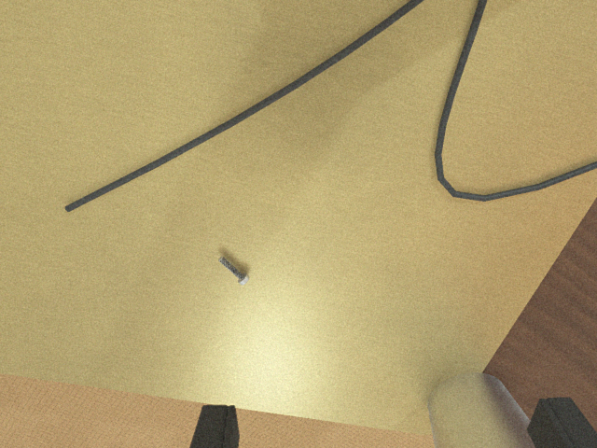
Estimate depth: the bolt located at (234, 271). 26.6 centimetres.
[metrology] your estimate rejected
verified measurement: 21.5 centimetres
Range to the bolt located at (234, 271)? 21.5 centimetres.
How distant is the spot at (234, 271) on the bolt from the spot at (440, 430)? 14.9 centimetres.
